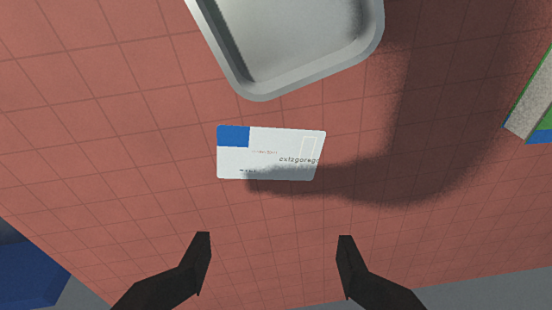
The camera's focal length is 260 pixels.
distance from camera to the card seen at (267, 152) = 21.2 cm
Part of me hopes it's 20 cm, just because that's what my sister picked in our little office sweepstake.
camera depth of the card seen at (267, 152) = 21.2 cm
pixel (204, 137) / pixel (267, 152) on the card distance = 5.1 cm
